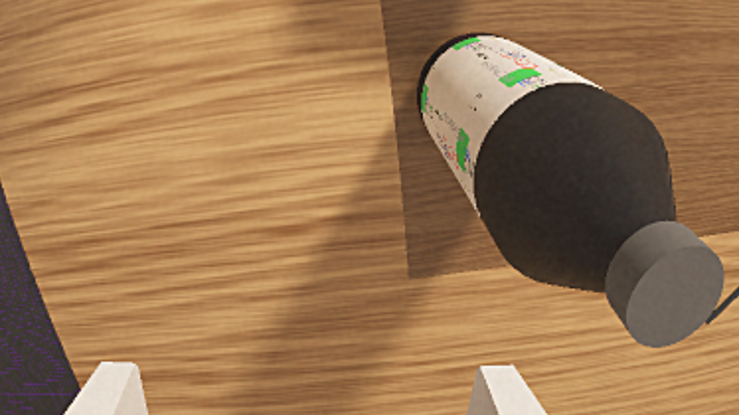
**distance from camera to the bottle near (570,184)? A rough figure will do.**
6 in

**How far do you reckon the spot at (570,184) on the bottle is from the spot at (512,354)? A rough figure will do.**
10 in

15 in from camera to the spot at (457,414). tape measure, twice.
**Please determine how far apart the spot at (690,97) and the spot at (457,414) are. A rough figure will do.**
10 in

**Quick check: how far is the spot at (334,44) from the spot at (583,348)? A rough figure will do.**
10 in

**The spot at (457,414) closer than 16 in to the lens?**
yes

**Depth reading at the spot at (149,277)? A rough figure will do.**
12 in

